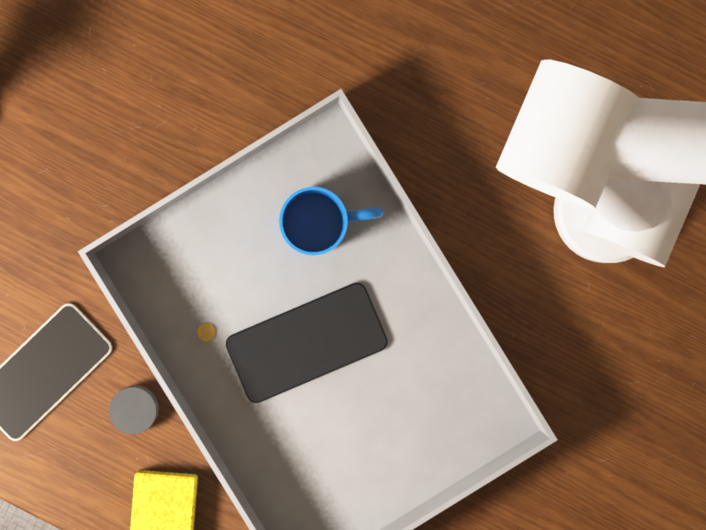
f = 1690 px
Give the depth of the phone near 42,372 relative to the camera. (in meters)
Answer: 1.7m
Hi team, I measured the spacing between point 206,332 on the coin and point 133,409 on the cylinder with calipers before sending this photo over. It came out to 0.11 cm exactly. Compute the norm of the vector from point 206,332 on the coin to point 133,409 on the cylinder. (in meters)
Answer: Roughly 0.11m. The 0.11 cm figure must have the wrong number or unit.
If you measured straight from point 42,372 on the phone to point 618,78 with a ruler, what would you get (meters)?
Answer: 0.65m
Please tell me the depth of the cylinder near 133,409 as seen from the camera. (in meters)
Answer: 1.69m
